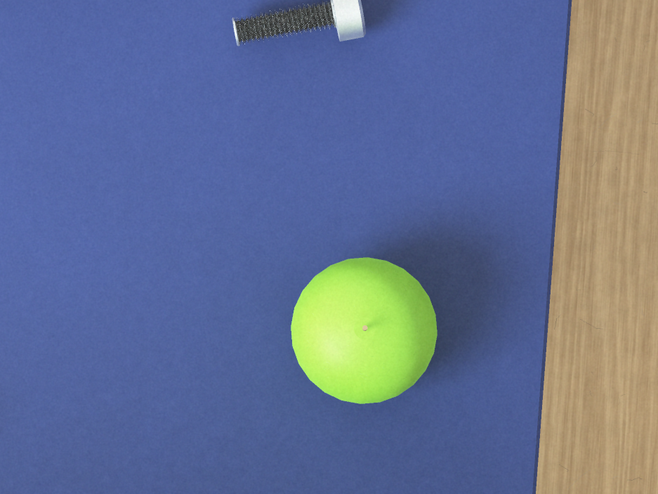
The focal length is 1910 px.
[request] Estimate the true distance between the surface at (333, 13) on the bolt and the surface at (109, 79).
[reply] Roughly 126 mm.
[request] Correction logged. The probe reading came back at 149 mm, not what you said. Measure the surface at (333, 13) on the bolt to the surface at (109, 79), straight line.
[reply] 149 mm.
